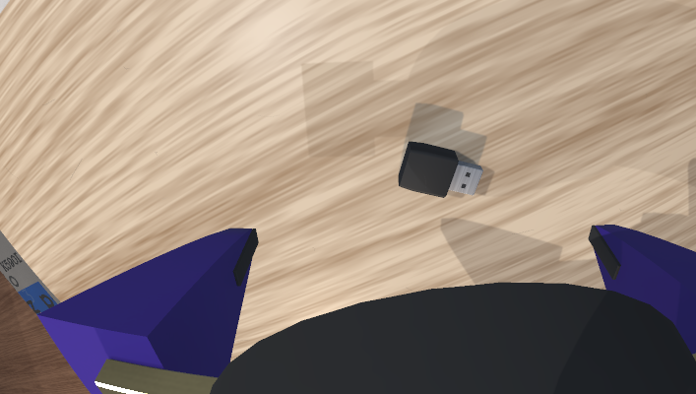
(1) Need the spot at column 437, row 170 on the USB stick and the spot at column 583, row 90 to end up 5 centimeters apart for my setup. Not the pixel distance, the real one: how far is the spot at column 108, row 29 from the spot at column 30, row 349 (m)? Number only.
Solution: 1.865
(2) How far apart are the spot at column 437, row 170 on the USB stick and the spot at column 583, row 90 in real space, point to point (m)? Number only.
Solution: 0.07
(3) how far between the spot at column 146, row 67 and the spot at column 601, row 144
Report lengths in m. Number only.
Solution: 0.196
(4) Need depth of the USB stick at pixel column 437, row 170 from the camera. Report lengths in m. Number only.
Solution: 0.16
